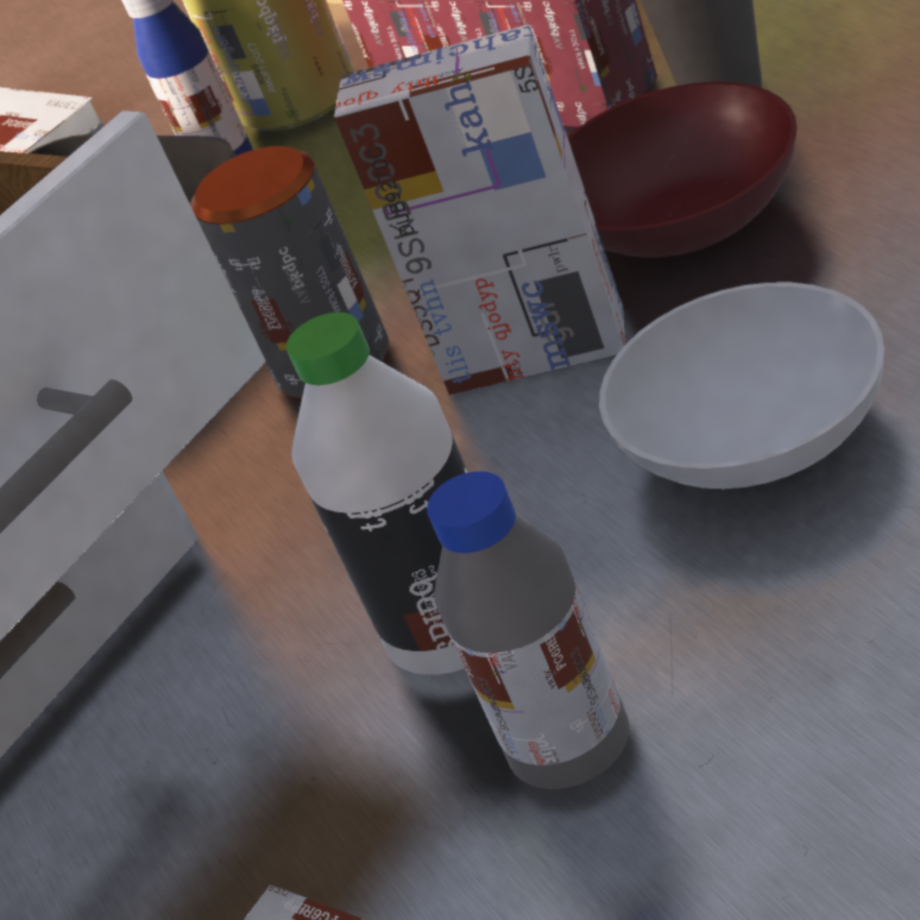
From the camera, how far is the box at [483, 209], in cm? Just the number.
90.2
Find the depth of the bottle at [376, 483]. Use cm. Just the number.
74.7
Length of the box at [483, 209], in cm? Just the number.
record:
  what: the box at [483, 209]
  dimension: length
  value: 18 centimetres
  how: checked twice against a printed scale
18
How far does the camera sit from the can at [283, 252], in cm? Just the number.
97.8
